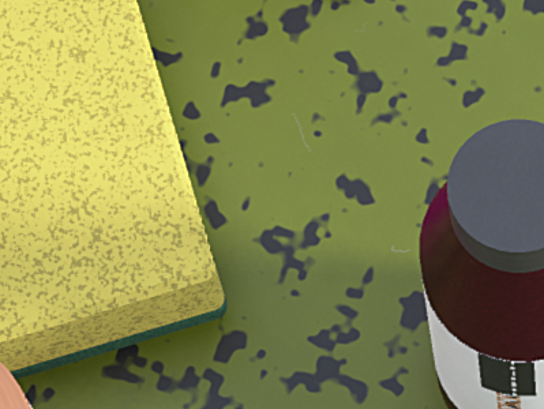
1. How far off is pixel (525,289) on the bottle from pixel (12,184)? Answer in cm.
15.5 centimeters
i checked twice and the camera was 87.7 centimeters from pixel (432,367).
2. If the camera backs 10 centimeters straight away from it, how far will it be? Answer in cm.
97.7 centimeters
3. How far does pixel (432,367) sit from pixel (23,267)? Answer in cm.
10.8 centimeters
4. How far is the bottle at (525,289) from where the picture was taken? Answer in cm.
76.7 centimeters
